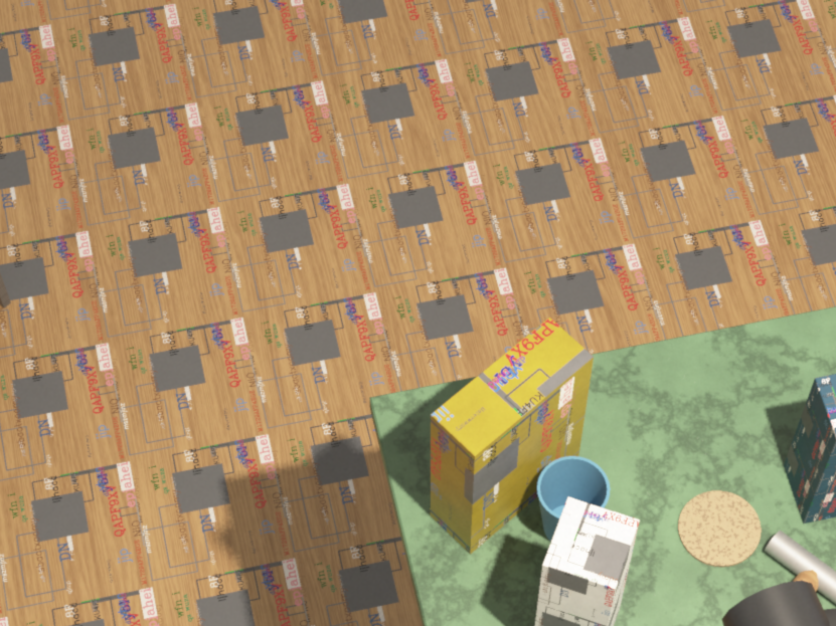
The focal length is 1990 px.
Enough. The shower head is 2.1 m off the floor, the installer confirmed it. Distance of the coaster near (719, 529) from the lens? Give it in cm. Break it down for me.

Actual size ≈ 8.5 cm
Endpoints: (678, 528), (760, 528)
Size in the image = 760 - 678 = 82 px
Depth = focal length · actual size / size in the image = 1990 · 8.5 / 82 = 206.3 cm
